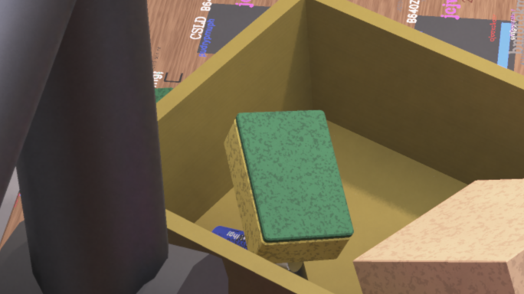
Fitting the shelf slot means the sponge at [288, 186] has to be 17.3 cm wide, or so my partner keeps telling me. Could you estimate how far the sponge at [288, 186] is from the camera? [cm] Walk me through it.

Real span ≈ 7.3 cm
Edge pixels: (236, 197), (339, 174)
Span in pixels = √((339 − 236)² + (197 − 174)²) = 106 px
Focal length ≈ 1760 px
Depth = focal length × real span ÷ span in pixels = 1760 × 7.3 ÷ 106 = 121.2 cm
